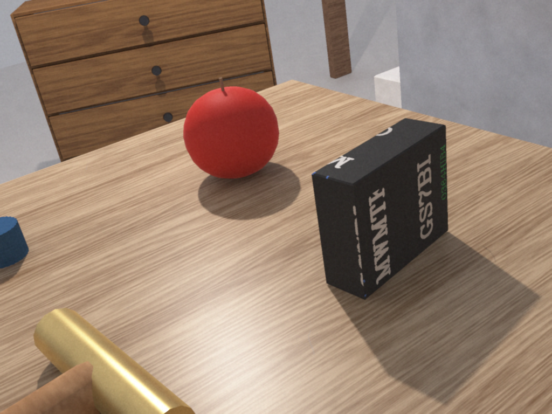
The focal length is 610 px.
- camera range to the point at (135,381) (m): 0.269
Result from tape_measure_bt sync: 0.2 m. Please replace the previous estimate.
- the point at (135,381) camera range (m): 0.2
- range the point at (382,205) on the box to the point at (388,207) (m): 0.005
